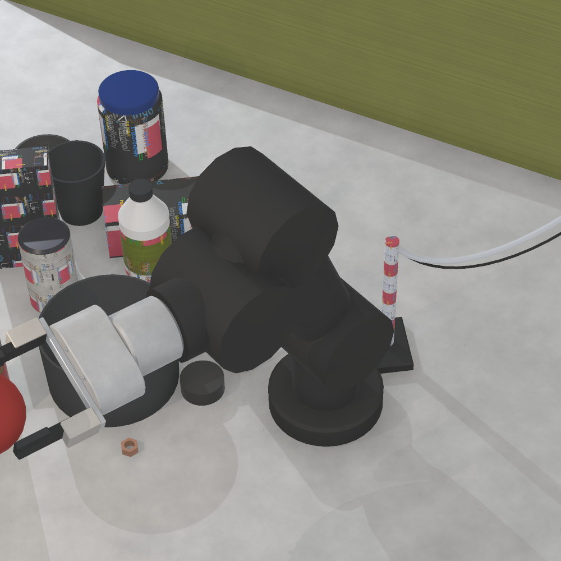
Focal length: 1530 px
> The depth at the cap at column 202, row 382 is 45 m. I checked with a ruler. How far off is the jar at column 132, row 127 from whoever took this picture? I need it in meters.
2.1 m
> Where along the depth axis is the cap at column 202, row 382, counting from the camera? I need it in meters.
About 1.9 m, going by the photo. Is 45 m a typo?
